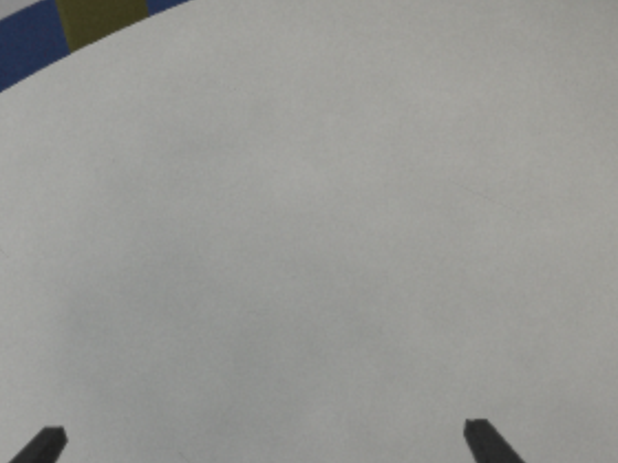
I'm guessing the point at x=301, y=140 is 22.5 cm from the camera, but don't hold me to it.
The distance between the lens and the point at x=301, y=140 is 26.2 cm.
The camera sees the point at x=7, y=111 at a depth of 31.4 cm.
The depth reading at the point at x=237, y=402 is 15.6 cm.
